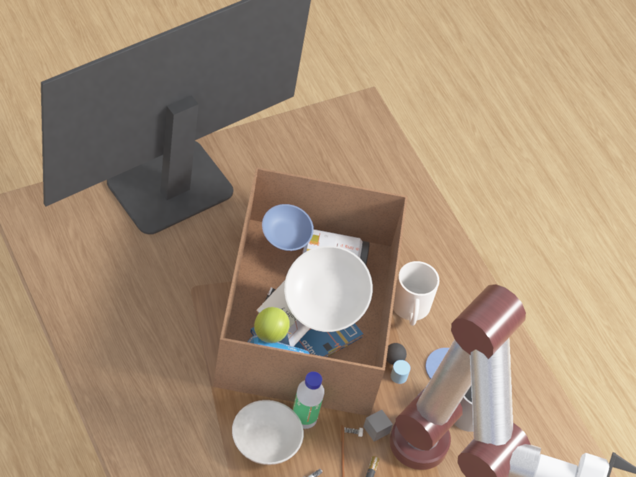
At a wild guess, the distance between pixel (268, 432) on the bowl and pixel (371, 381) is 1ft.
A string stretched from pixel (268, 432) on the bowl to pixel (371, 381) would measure 0.7ft.
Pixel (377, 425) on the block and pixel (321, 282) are 0.9ft apart.
